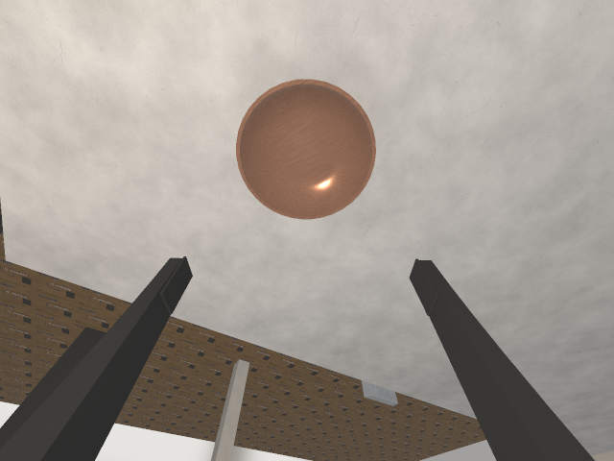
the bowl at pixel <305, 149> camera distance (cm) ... 22.6
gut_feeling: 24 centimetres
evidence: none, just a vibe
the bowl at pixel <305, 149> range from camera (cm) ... 22.6
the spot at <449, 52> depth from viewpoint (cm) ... 18.8
